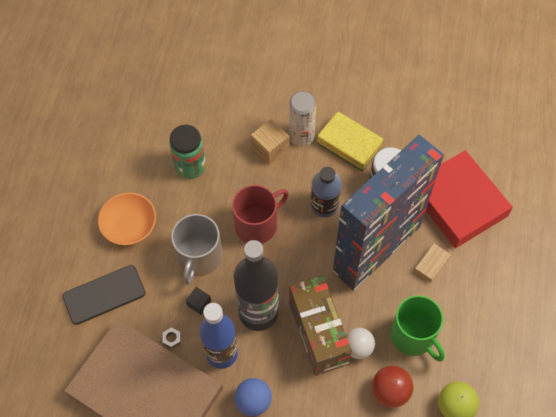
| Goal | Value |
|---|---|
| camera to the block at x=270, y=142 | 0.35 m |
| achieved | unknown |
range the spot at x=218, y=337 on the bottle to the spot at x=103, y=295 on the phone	0.31 m
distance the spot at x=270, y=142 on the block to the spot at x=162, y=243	0.3 m
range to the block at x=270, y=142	1.78 m
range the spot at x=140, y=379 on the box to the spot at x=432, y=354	0.53 m
